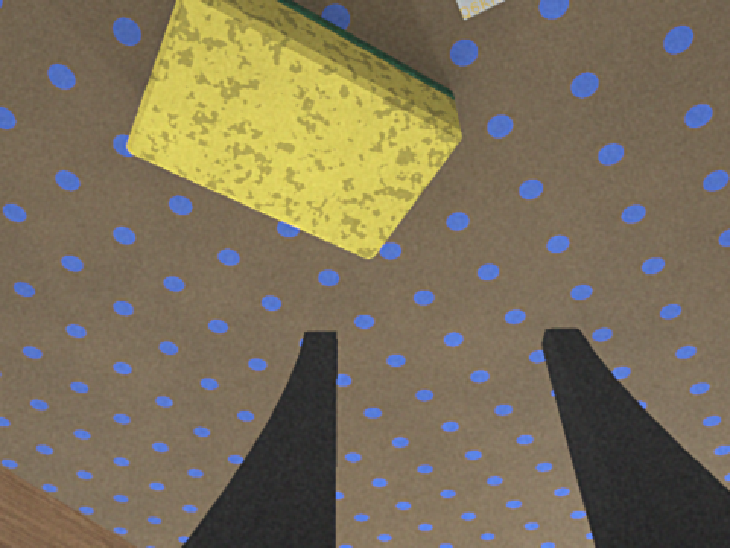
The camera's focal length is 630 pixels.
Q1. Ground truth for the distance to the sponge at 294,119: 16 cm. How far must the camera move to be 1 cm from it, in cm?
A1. 15 cm

